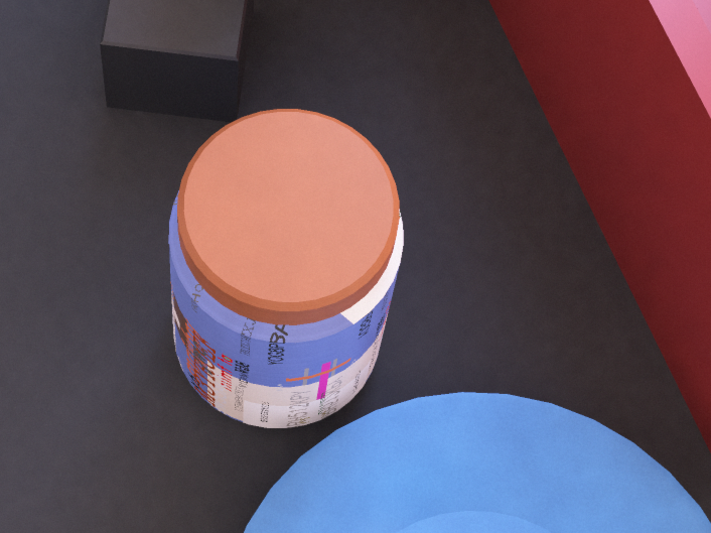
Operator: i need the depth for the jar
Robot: 54.2 centimeters.
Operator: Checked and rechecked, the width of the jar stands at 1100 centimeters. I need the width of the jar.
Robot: That 1100 centimeters doesn't fit this picture. I'd estimate 6.8 centimeters.
